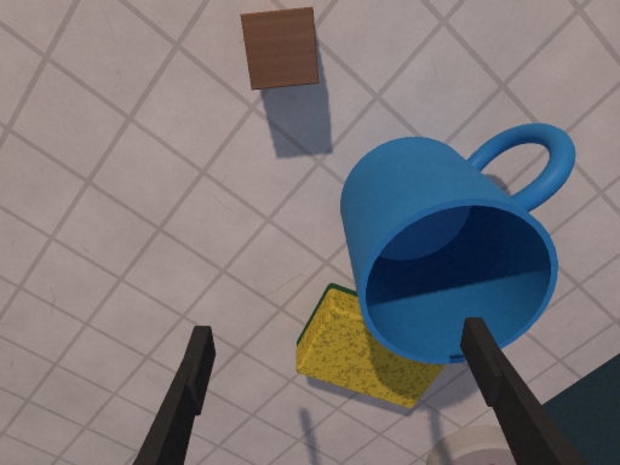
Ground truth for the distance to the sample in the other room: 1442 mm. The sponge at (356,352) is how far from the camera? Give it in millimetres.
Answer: 285
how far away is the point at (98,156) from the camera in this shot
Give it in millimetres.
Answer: 252
